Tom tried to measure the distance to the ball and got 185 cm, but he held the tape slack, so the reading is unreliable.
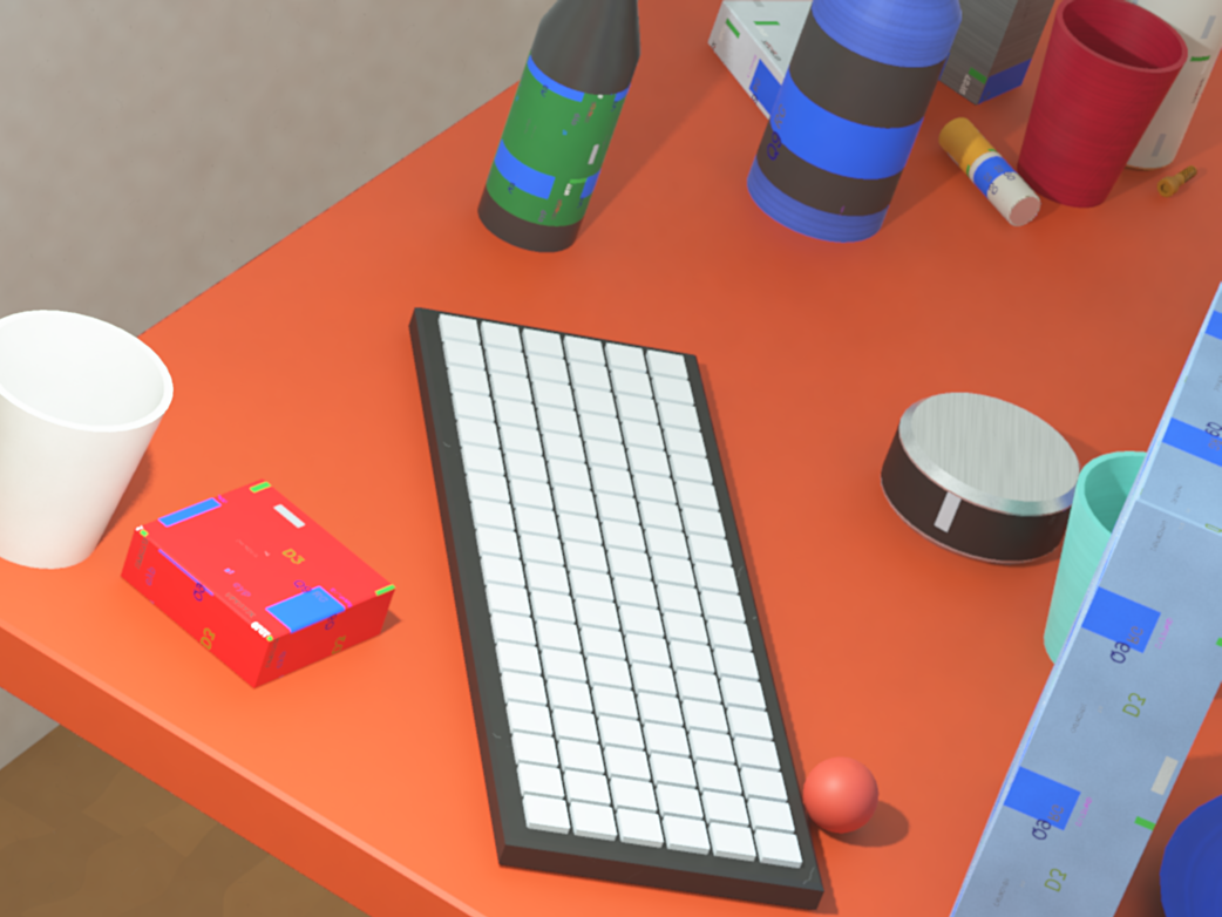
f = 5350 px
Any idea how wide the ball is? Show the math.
Depth ≈ 211.8 cm
Endpoints: (803, 795), (877, 795)
Size in pixels = 877 − 803 = 74 px
Actual size = depth × size in pixels / focal length = 211.8 × 74 / 5350 = 2.9 cm
